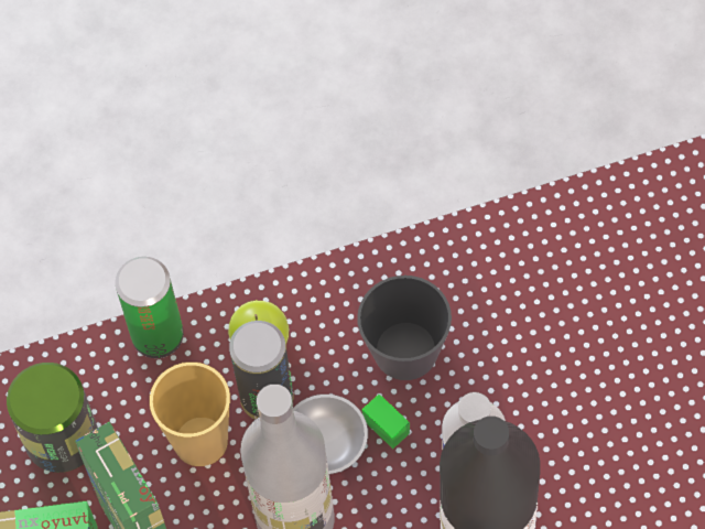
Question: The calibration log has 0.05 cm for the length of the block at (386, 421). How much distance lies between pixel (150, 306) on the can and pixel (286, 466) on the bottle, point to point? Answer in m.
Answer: Approx. 0.26 metres

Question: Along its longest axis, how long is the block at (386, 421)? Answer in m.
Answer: Roughly 0.05 metres. The 0.05 cm figure must have the wrong number or unit.

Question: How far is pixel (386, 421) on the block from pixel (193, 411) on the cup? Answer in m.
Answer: Approx. 0.19 metres

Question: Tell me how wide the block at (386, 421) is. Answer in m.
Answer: Approx. 0.03 metres

